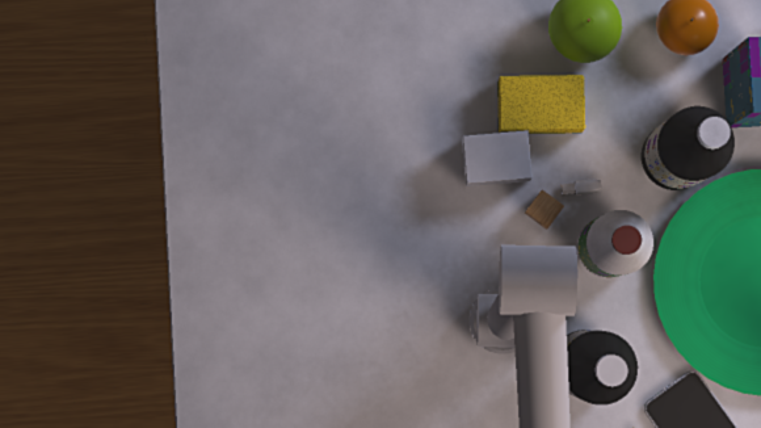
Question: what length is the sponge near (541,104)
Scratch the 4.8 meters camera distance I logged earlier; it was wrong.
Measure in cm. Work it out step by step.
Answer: Distance ≈ 223.8 cm
Endpoints: (497, 104), (584, 104)
Span in the image = 584 - 497 = 87 px
Focal length ≈ 2020 px
Actual span = distance · span in the image / focal length = 223.8 · 87 / 2020 = 9.6 cm
